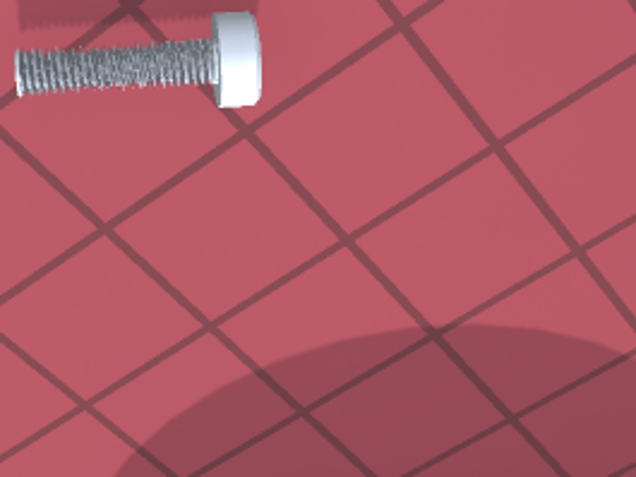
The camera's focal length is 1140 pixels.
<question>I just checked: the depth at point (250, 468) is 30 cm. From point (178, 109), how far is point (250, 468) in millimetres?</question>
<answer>111 millimeters.</answer>
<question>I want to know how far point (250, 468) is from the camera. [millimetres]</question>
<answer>300 millimeters.</answer>
